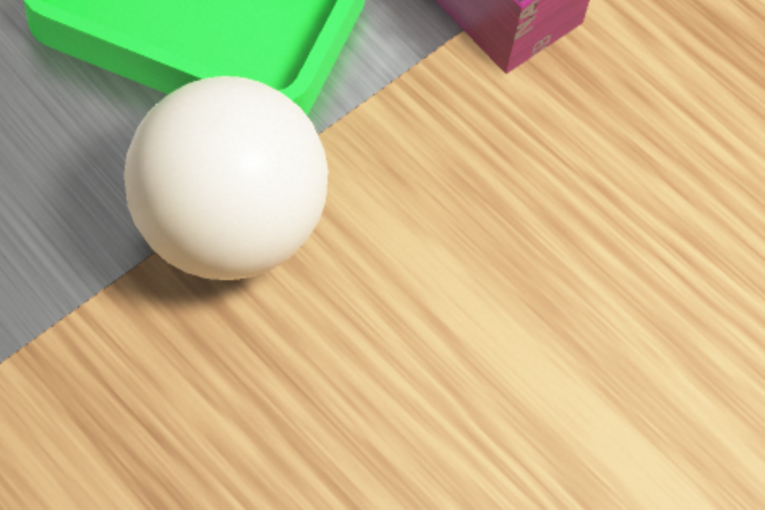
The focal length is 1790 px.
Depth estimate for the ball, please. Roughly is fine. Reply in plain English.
The camera is 0.55 m from the ball.

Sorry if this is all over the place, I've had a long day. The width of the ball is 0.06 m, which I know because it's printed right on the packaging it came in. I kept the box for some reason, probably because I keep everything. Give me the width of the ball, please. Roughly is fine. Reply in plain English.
0.06 m

